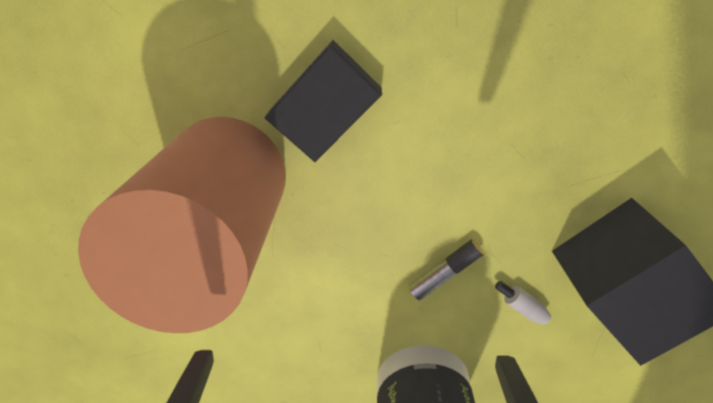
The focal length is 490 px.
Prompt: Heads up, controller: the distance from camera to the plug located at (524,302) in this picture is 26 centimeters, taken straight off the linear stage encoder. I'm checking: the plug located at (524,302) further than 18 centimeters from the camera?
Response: Yes.

